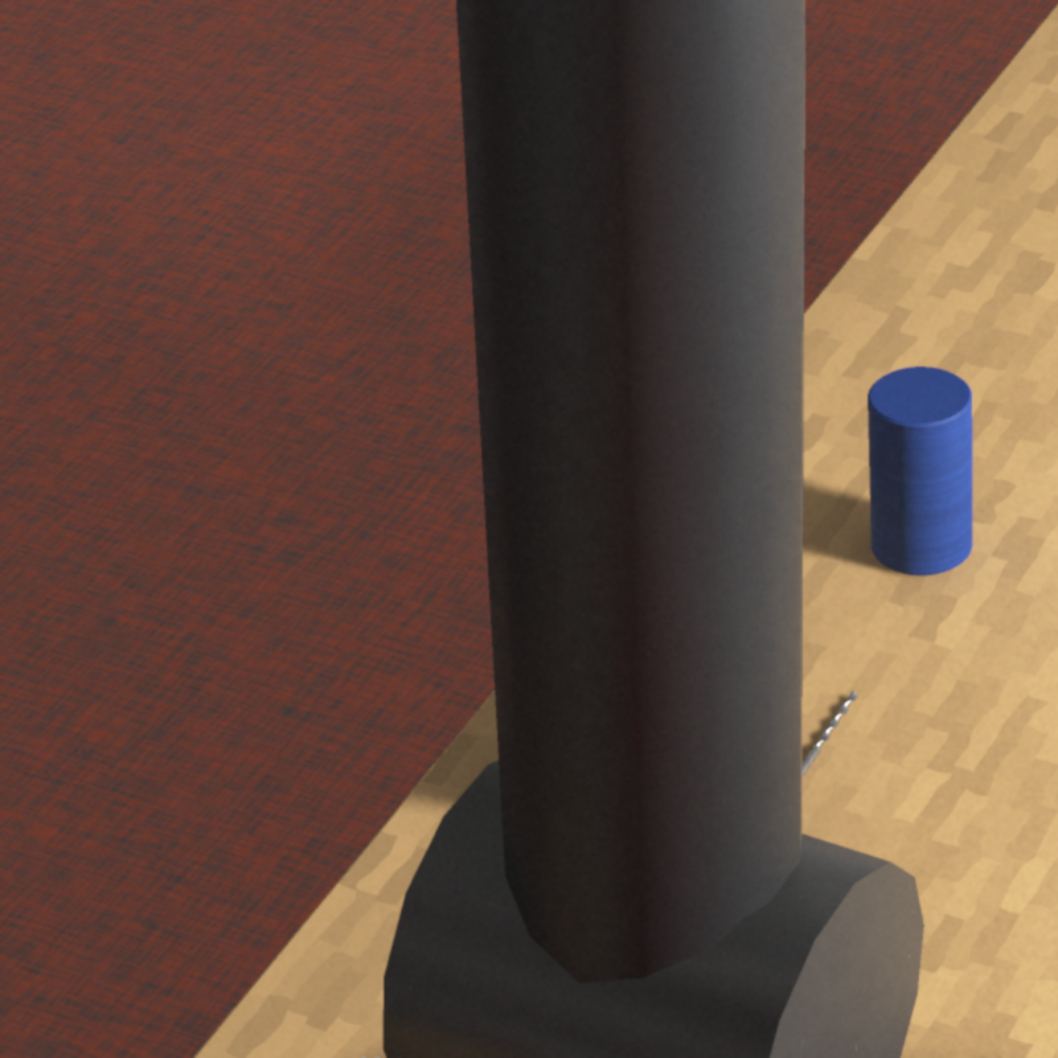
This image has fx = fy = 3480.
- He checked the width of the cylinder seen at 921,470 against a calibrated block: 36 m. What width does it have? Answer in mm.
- I think there's been a mix-up: it looks like 36 mm, not 36 m.
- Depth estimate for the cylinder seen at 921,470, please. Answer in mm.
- around 1211 mm
